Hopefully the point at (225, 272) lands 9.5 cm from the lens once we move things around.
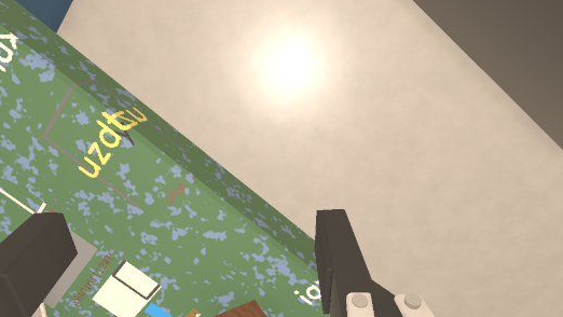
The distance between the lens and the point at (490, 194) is 99 cm.
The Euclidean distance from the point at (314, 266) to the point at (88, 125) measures 12.2 cm.
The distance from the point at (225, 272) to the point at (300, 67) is 83.3 cm.
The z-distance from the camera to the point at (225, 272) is 16.9 cm.
